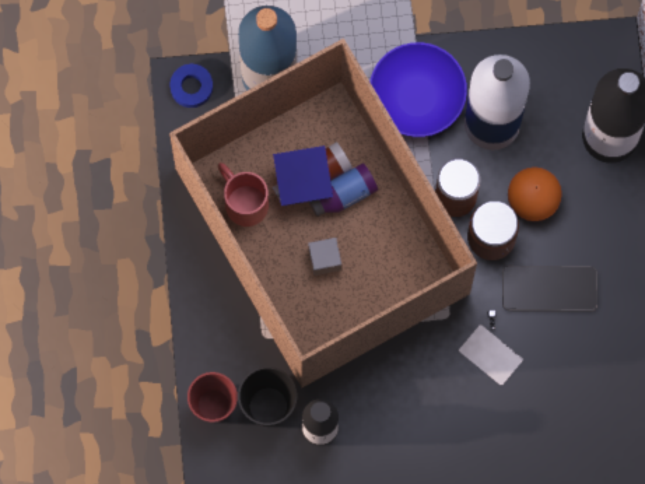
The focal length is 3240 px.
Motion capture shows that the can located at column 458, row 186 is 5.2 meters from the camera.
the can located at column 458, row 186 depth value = 5.2 meters
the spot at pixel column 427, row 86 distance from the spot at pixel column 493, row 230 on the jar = 0.3 meters
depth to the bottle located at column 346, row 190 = 5.3 meters
